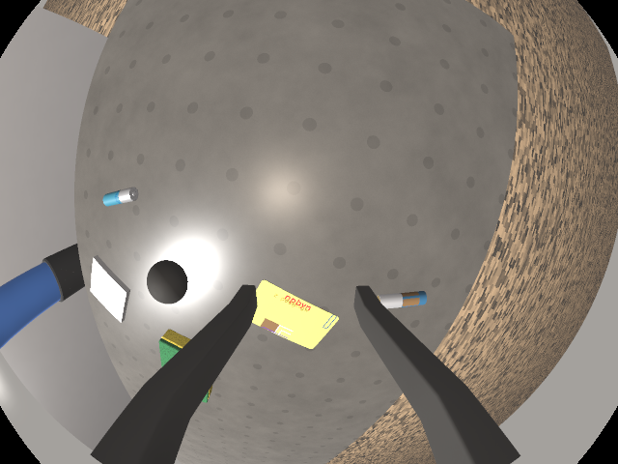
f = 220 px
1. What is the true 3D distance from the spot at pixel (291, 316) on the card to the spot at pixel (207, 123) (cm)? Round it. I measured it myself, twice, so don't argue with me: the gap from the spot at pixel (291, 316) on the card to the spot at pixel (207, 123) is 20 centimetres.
20 centimetres
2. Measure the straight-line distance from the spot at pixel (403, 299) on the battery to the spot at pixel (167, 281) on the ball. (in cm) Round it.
22 centimetres
